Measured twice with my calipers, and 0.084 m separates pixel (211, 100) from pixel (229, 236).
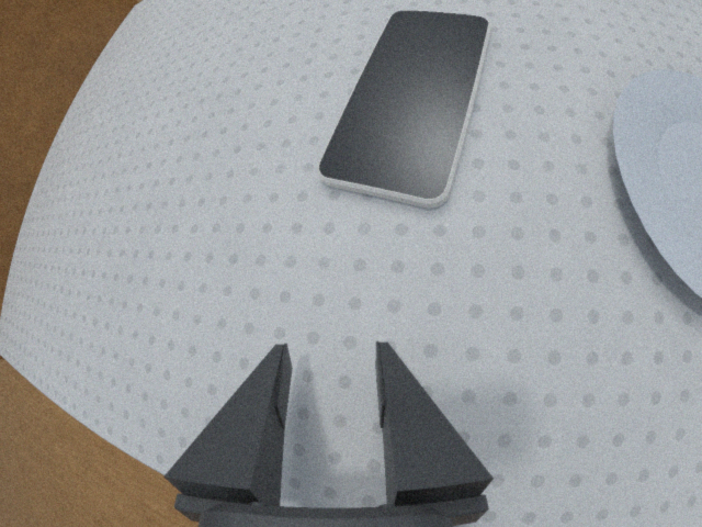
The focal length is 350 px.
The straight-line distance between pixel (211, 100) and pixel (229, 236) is 0.084 m.
